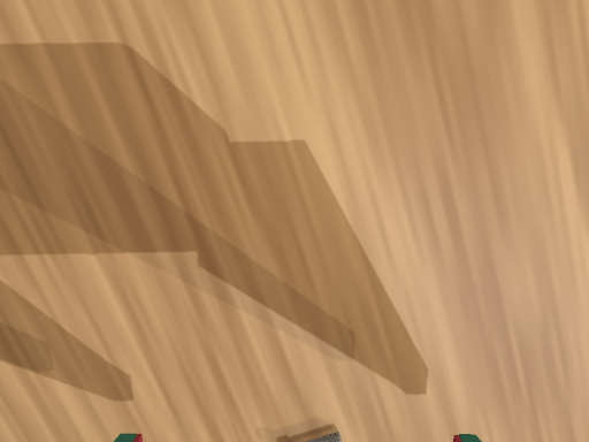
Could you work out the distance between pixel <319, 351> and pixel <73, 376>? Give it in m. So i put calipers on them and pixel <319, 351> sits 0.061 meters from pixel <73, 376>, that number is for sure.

0.061 meters

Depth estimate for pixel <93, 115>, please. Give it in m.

about 0.092 meters

